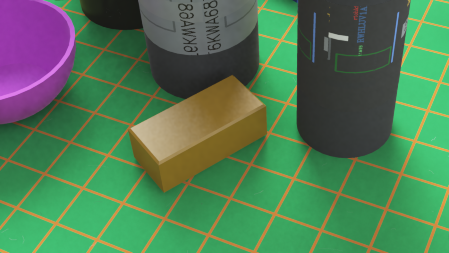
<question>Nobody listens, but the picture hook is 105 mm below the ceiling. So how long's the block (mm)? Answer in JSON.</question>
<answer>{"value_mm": 81}</answer>
